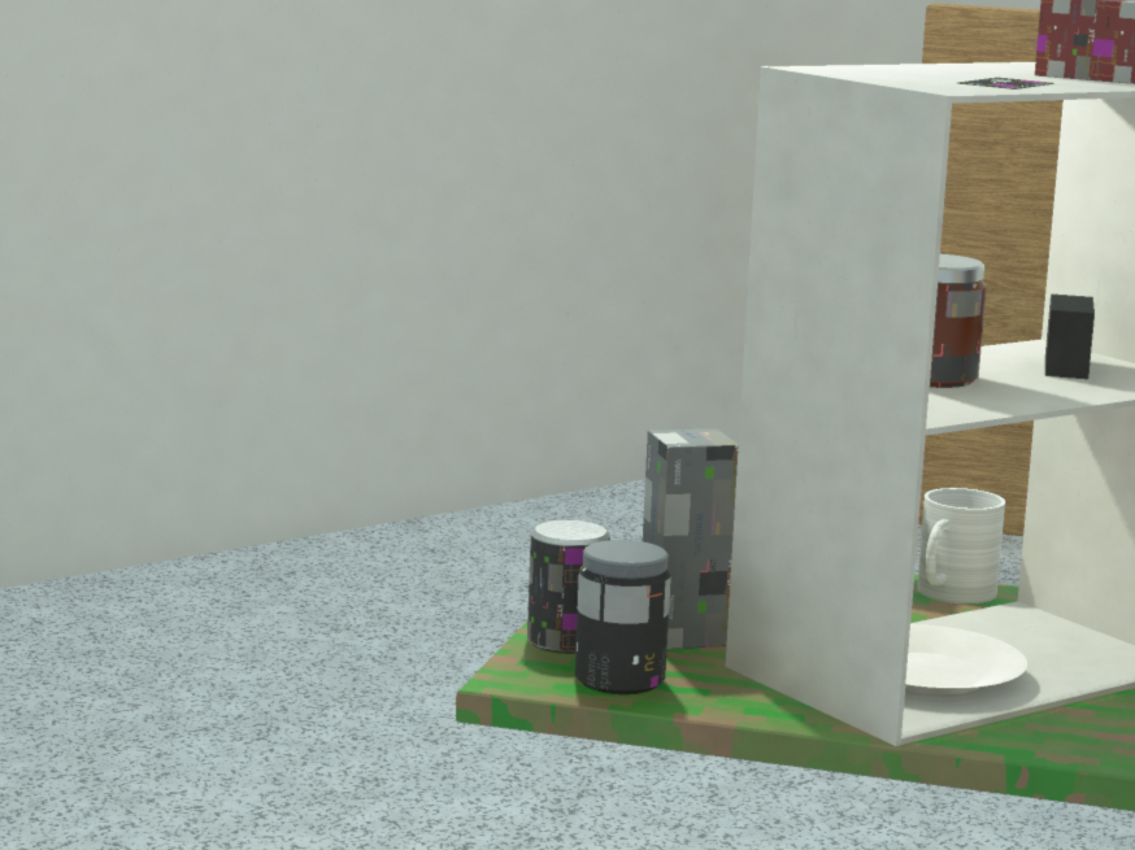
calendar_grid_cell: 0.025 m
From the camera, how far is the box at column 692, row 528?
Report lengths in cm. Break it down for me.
Real span ~ 8.4 cm
Edges: (643, 536), (731, 540)
Span in the image = sqrt((731 - 643)**2 + (540 - 536)**2) = 88 px
Focal length ~ 2410 px
Depth = focal length * real span / span in the image = 2410 * 8.4 / 88 = 230.0 cm
